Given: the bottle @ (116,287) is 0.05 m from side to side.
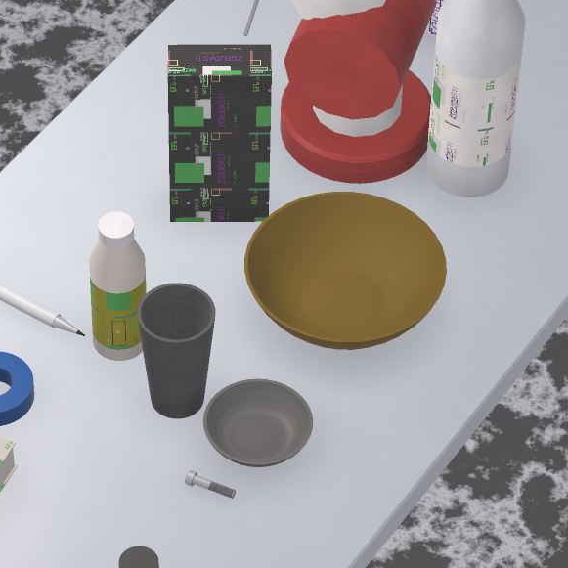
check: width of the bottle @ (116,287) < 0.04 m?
No
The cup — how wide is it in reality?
Approx. 0.06 m
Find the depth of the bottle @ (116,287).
Approx. 2.65 m
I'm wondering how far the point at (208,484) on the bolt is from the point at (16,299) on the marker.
Approx. 0.28 m
